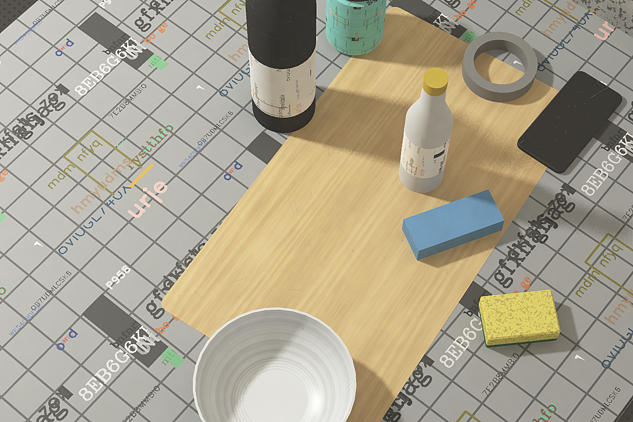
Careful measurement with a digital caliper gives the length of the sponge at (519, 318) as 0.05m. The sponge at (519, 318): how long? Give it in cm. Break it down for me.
Physical size = 5.0 cm (your figure)
There's nothing to calculate: the length is 5.0 cm.
